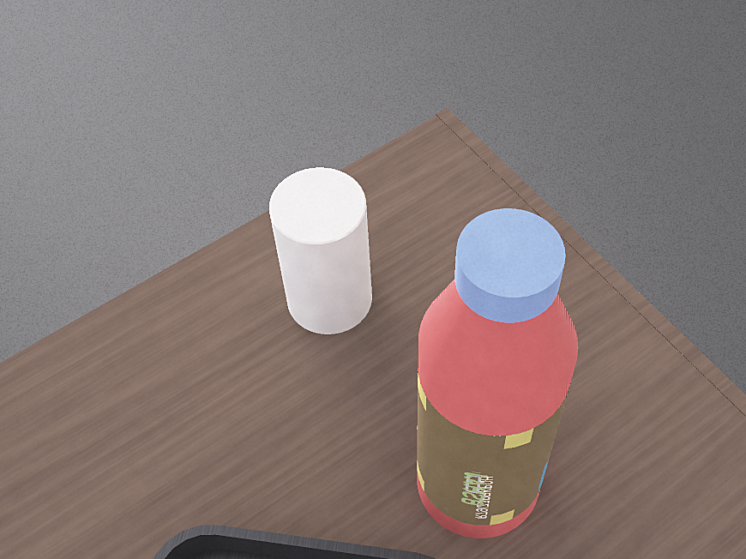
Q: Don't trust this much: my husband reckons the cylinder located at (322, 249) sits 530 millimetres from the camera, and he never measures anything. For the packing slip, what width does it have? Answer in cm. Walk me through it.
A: Distance ~ 40.9 cm
Endpoints: (278, 253), (368, 248)
Size in pixels = sqrt((368 - 278)**2 + (253 - 248)**2) = 90 px
Focal length ~ 1010 px
Physical size = distance * size in pixels / focal length = 40.9 * 90 / 1010 = 3.6 cm
